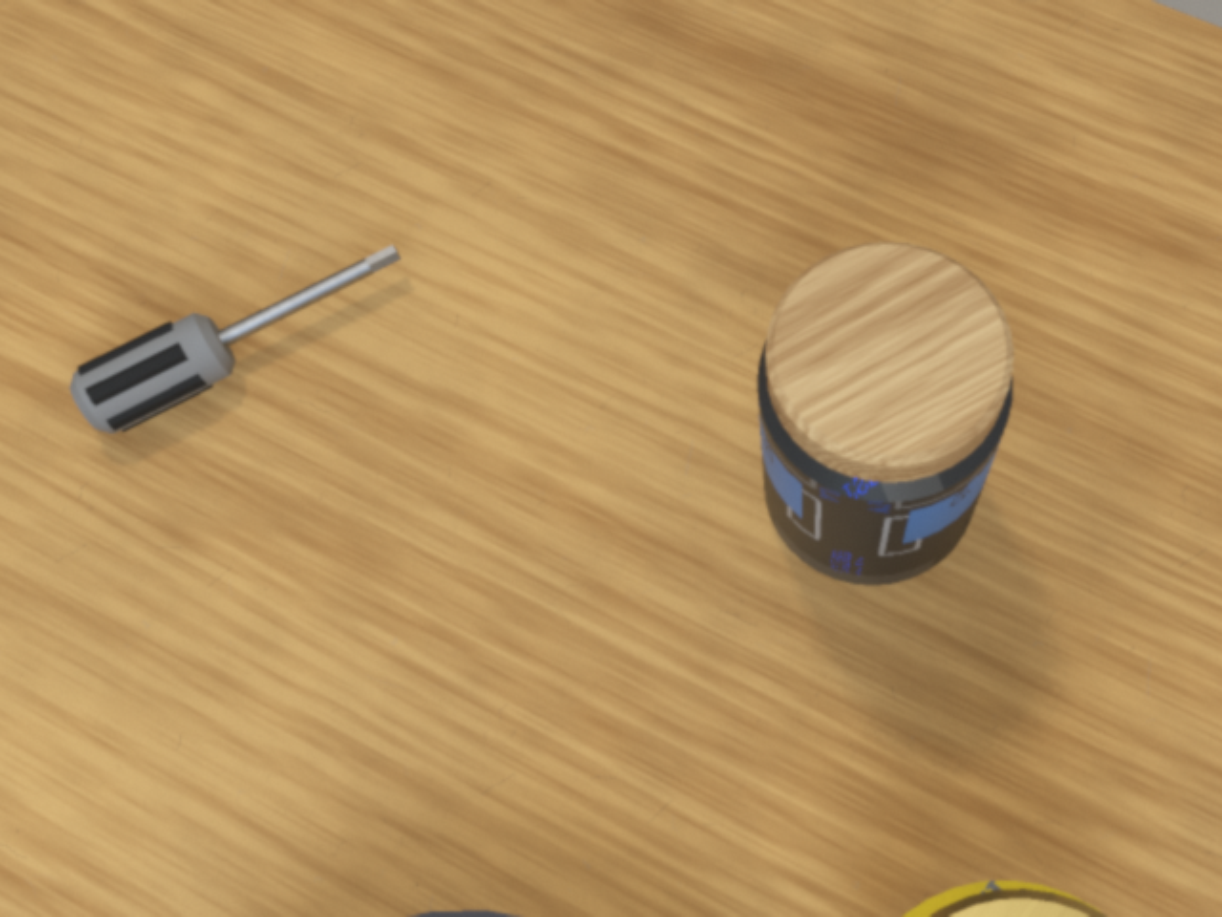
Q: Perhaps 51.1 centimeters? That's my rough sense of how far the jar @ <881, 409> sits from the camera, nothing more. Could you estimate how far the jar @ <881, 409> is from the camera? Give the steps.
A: Actual span ≈ 6.1 cm
Edges: (758, 378), (996, 446)
Span in the image = sqrt((996 - 758)^2 + (446 - 378)^2) = 248 px
Focal length ≈ 1370 px
Depth = focal length * actual span / span in the image = 1370 * 6.1 / 248 = 33.7 cm
